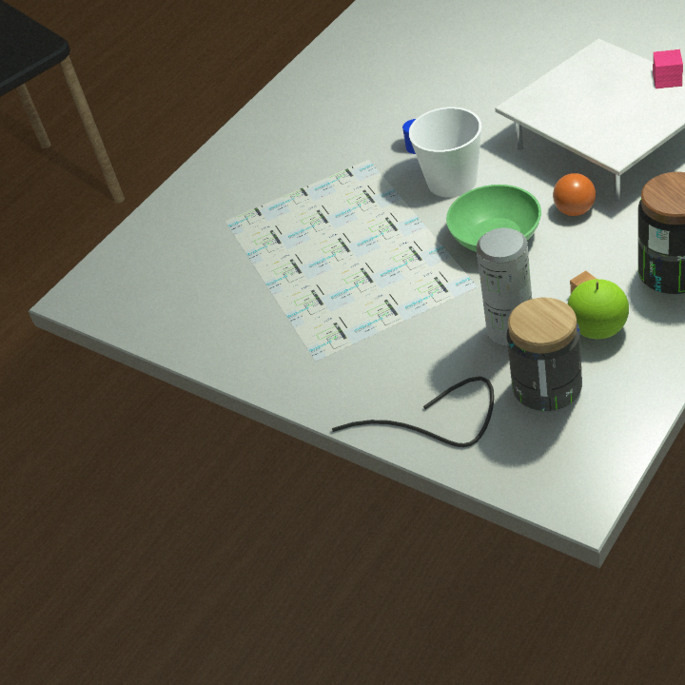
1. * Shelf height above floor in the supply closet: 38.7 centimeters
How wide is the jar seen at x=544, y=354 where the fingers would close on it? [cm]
7.1
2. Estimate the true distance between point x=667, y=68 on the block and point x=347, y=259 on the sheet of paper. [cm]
45.5
